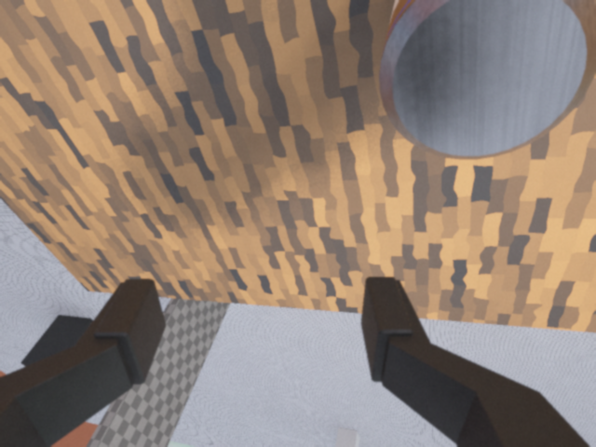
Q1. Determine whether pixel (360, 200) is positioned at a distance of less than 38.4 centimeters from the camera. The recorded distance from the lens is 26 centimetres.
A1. yes

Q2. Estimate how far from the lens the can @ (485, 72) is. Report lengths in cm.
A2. 8.2 centimeters

